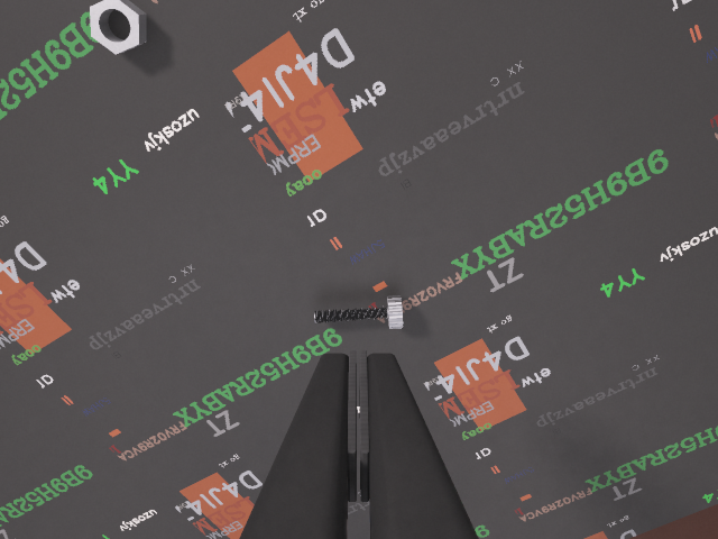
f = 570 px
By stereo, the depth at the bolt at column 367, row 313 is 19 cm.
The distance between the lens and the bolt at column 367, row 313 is 19 cm.
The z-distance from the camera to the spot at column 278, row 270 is 19 cm.
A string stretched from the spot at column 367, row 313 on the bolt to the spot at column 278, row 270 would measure 3 cm.
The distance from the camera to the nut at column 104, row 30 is 15 cm.
